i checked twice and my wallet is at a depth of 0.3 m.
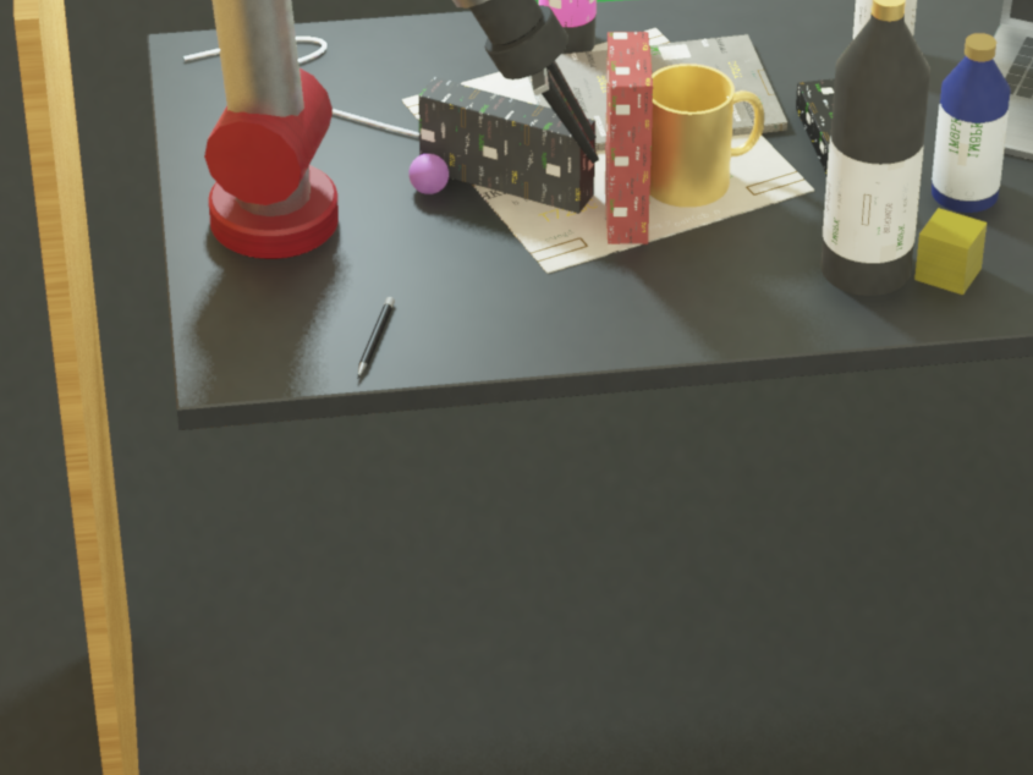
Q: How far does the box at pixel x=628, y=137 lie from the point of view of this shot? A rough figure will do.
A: about 3 m
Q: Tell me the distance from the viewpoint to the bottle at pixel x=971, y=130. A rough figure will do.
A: about 3.1 m
